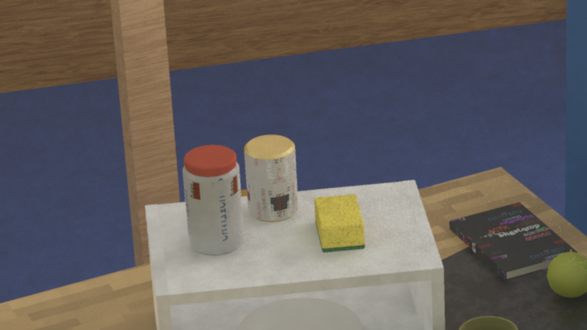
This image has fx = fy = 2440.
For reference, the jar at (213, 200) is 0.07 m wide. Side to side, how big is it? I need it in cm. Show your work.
True size = 7.0 cm (as stated)
Answer: 7.0 cm
